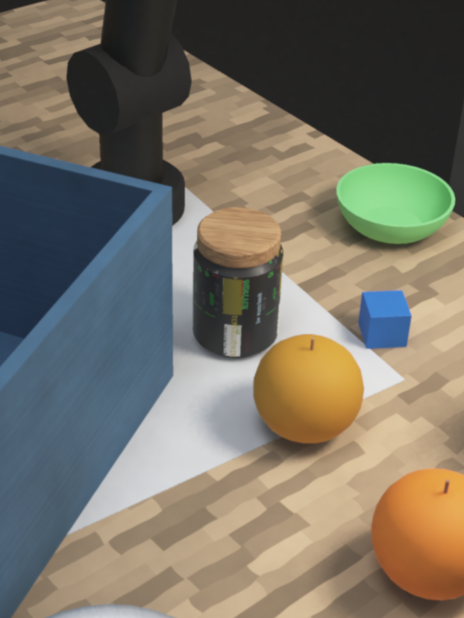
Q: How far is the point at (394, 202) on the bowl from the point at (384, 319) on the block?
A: ~8 inches.
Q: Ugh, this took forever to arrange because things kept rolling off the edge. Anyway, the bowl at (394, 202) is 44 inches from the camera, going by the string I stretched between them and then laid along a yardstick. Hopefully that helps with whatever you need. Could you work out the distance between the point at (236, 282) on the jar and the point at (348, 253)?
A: ~8 inches.
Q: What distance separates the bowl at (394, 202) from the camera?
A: 44 inches.
